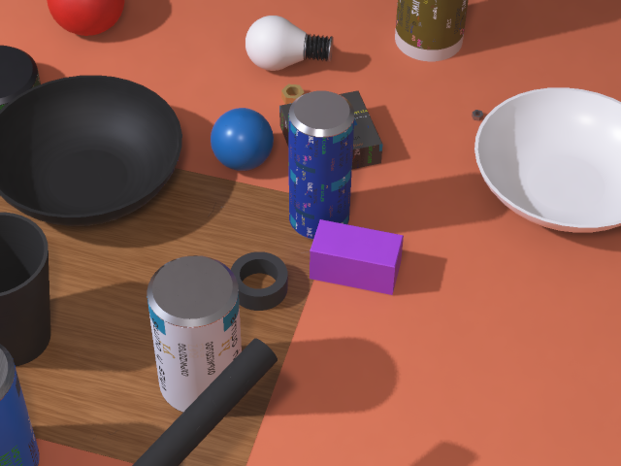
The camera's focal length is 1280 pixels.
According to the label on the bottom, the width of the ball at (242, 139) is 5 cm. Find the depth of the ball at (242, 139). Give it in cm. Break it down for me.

True span = 5.0 cm (from the question)
Edges: (211, 139), (273, 139)
Span in pixels = 273 − 211 = 62 px
Depth = focal length × true span ÷ span in pixels = 1280 × 5.0 ÷ 62 = 103.2 cm
